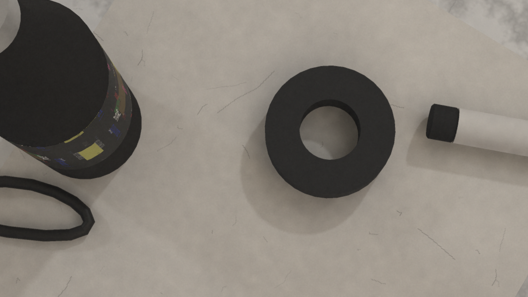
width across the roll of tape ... 6.8 centimeters
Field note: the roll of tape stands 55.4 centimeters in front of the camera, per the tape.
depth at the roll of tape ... 55.4 centimeters
